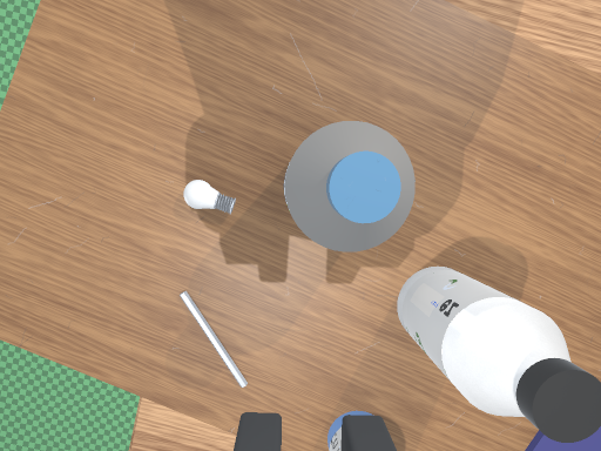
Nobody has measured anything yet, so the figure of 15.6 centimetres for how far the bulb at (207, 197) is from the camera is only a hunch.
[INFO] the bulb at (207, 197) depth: 31.7 centimetres
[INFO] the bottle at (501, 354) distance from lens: 21.3 centimetres
